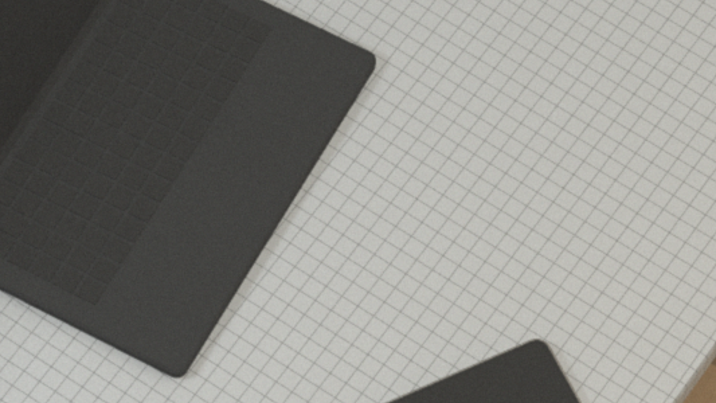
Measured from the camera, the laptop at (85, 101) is 8.4 feet away.
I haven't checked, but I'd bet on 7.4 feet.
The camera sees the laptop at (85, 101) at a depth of 8.4 feet.
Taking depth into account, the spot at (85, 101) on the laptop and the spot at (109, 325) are 0.6 feet apart.
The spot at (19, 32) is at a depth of 8.3 feet.
